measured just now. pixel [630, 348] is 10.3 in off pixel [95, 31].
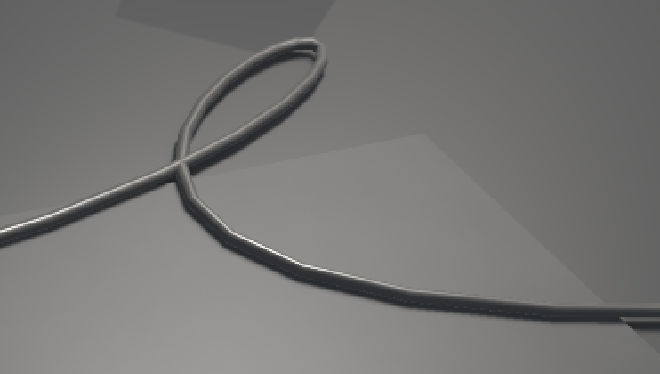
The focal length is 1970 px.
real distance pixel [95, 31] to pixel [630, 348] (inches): 10.3
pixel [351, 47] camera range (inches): 34
